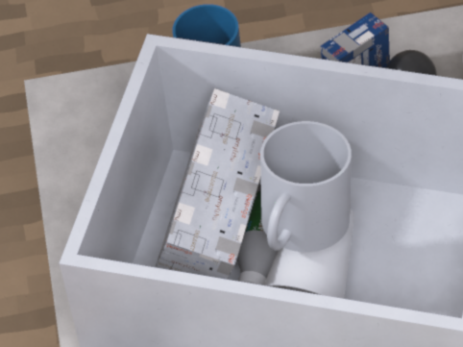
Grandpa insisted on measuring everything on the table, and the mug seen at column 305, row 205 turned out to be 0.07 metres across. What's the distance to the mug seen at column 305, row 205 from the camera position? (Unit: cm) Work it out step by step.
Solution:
Real size = 7.0 cm (given)
Endpoints: (261, 186), (350, 186)
Size in the image = 350 - 261 = 89 px
Focal length: about 2140 px
Distance = focal length * real size / size in the image = 2140 * 7.0 / 89 = 168.3 cm
